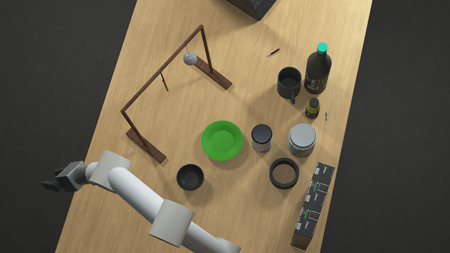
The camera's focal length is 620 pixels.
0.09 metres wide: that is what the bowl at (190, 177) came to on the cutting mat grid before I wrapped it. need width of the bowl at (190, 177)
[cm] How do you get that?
Real size = 9.0 cm (given)
No estimate is needed, so the answer is 9.0 cm.
